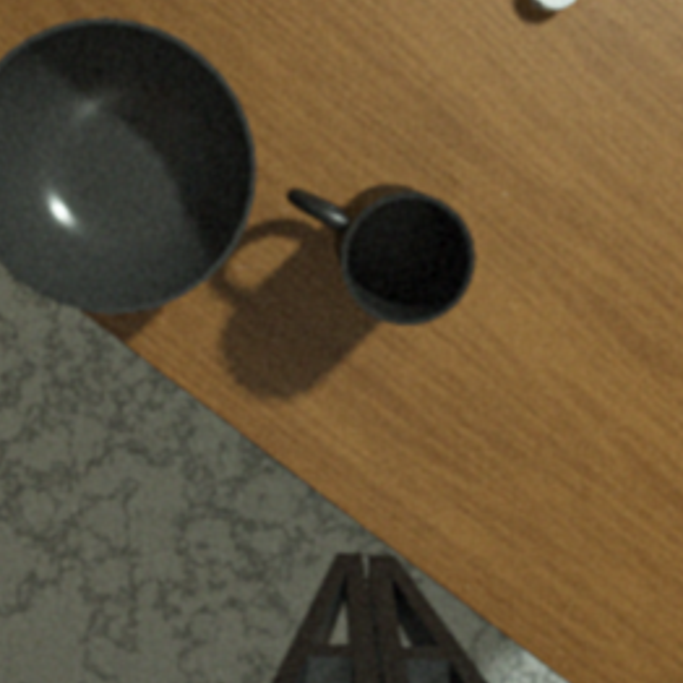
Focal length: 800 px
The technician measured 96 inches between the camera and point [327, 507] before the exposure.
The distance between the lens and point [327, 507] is 96 inches.
